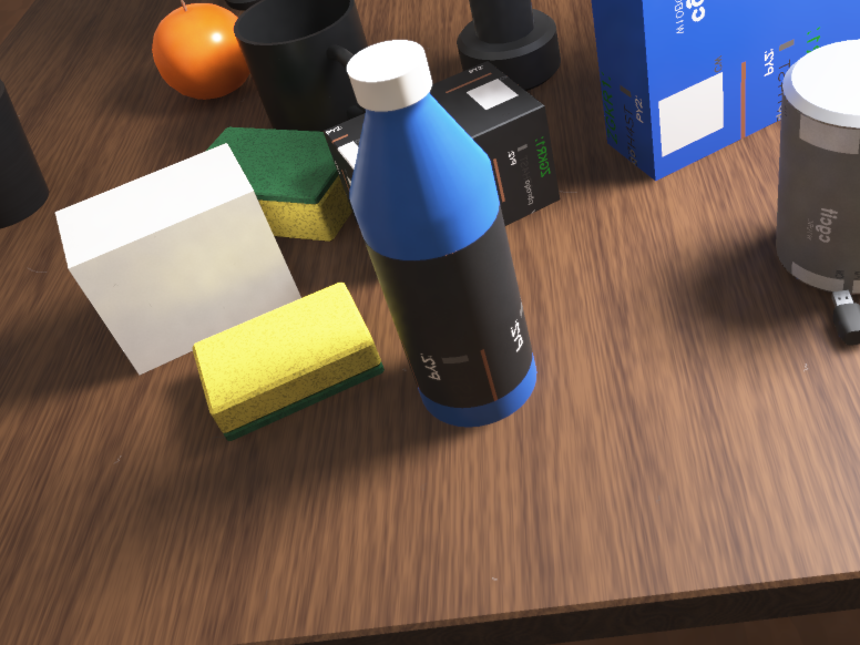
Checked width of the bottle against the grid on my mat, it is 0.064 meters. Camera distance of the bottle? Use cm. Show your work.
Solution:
Physical size ~ 6.4 cm (given)
Edges: (370, 256), (500, 210)
Apparent size = sqrt((500 - 370)**2 + (256 - 210)**2) = 138 px
Focal length ~ 920 px
Distance = focal length * physical size / apparent size = 920 * 6.4 / 138 = 42.7 cm
